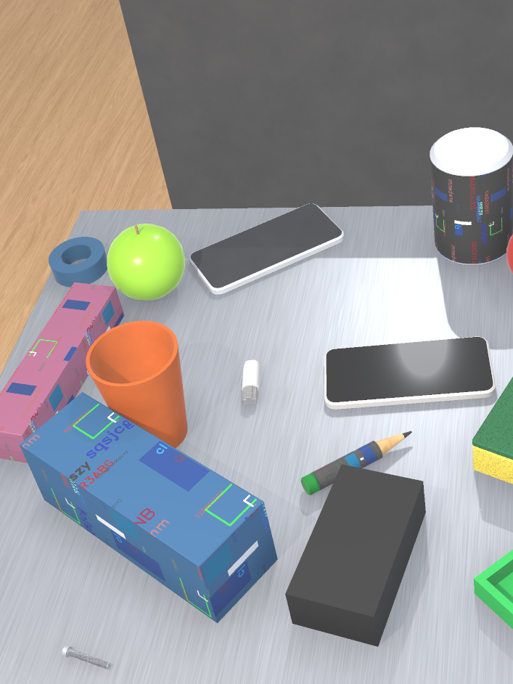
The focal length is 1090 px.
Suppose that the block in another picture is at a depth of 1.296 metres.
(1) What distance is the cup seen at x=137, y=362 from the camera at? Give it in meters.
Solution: about 0.923 metres
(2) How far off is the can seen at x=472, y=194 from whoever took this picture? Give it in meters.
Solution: about 0.974 metres
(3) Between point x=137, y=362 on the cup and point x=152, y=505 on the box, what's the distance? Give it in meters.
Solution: about 0.169 metres
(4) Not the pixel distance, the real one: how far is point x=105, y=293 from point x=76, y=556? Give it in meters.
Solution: about 0.274 metres
